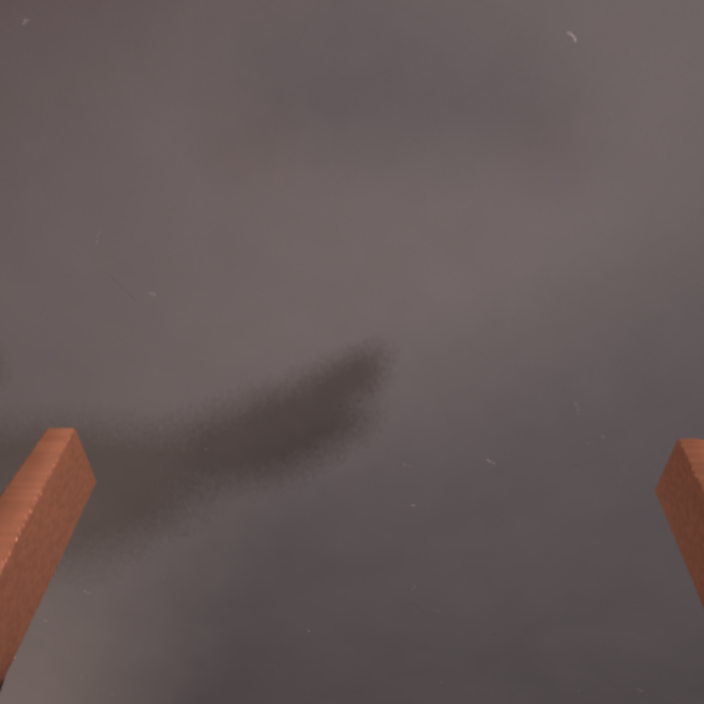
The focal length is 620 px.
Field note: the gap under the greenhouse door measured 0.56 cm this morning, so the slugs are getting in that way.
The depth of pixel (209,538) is 26.5 cm.
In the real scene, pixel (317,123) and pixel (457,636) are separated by 25.1 cm, point to point.
